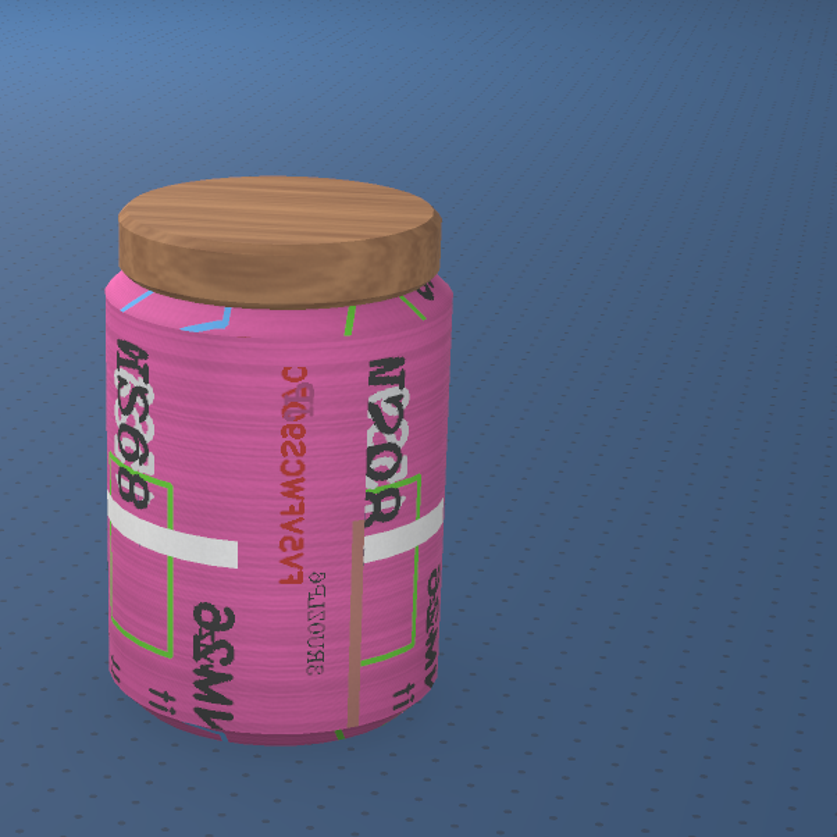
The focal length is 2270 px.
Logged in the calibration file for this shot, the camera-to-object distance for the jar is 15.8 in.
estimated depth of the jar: 15.8 in.
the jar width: 2.5 in.
